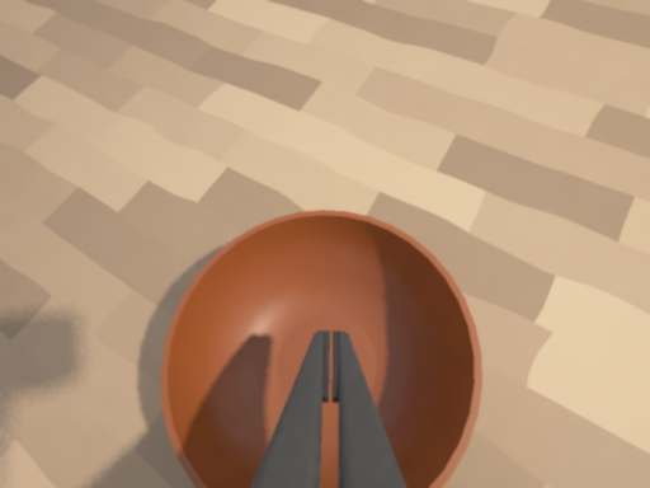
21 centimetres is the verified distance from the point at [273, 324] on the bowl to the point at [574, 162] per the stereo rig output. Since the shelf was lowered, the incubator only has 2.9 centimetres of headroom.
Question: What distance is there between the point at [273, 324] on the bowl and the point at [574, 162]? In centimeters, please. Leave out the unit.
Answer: 21

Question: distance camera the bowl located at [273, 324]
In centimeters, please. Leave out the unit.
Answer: 20.8

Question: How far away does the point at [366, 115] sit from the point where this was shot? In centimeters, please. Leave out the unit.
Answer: 27.1

